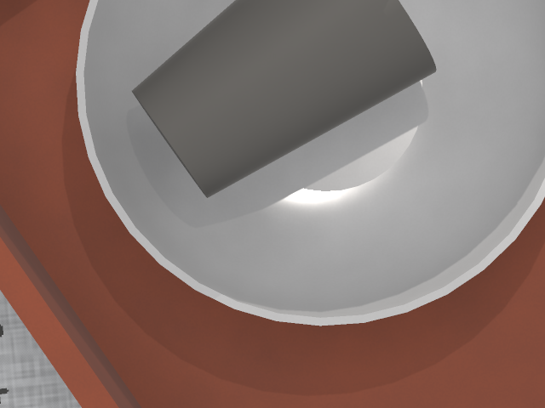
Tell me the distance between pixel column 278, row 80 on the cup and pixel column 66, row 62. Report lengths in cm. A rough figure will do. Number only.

11

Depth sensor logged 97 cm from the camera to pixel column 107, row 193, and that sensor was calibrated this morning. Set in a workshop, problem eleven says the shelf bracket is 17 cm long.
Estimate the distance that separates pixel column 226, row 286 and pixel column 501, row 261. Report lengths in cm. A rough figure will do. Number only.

12

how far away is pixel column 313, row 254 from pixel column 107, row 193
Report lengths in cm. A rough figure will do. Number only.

9

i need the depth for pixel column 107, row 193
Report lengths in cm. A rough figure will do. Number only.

97

